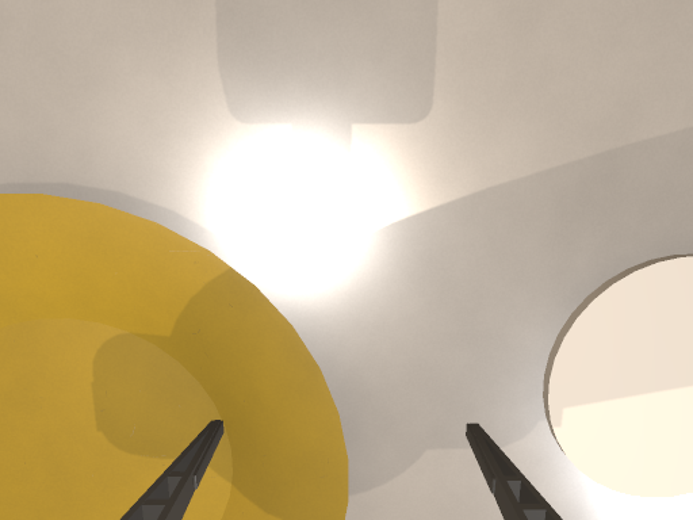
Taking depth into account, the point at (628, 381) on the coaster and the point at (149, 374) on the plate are 170 mm apart.
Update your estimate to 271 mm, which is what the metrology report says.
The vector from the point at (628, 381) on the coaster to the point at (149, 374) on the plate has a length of 271 mm.
